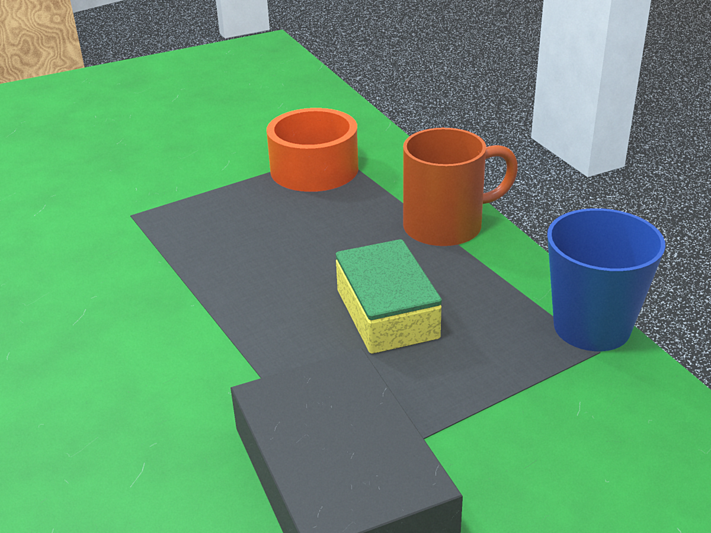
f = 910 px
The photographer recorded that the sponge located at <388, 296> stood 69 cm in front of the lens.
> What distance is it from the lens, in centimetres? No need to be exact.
69
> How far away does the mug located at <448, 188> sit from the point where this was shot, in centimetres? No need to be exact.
78
